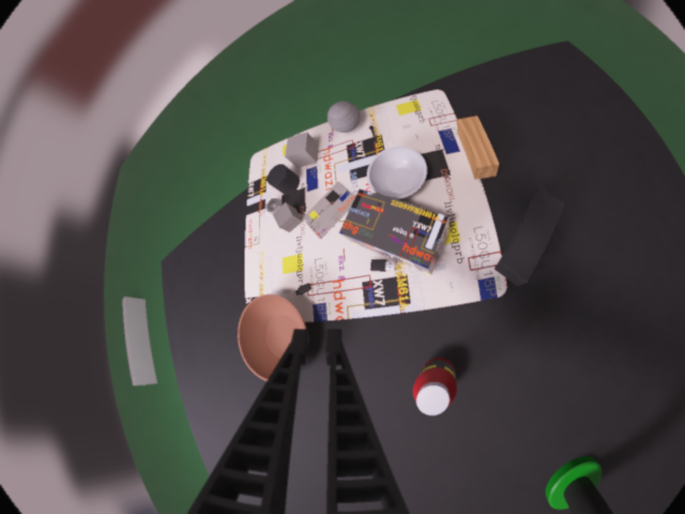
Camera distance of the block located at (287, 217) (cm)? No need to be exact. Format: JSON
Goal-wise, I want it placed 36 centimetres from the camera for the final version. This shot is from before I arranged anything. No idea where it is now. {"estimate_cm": 39}
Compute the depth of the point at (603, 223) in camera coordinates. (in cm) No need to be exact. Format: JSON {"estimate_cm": 22}
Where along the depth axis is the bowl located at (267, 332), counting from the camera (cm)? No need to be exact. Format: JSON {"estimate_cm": 39}
